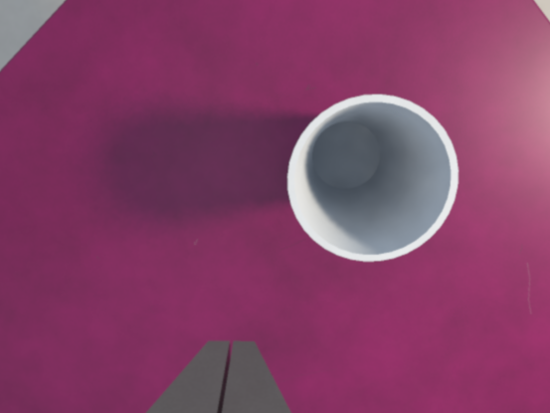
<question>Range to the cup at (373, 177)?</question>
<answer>299 millimetres.</answer>
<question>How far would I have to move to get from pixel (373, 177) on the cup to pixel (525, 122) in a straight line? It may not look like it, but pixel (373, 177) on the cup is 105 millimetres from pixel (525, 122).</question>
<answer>105 millimetres.</answer>
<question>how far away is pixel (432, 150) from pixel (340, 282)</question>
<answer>144 millimetres.</answer>
